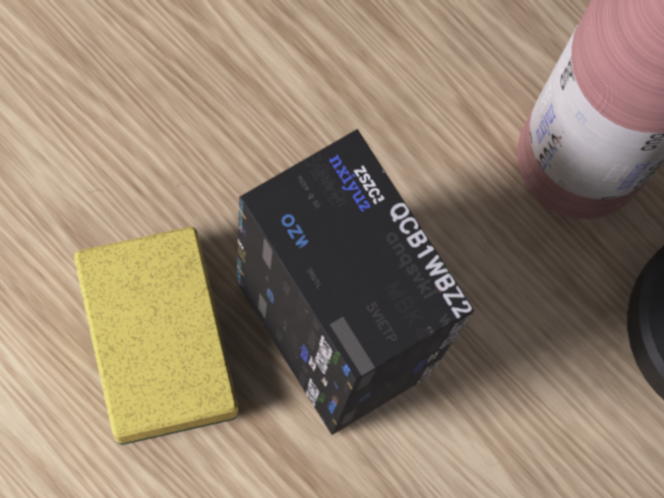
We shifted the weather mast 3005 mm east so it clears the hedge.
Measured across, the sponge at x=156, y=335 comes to 67 mm.
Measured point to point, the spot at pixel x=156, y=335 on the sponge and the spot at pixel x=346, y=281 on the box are 165 mm apart.
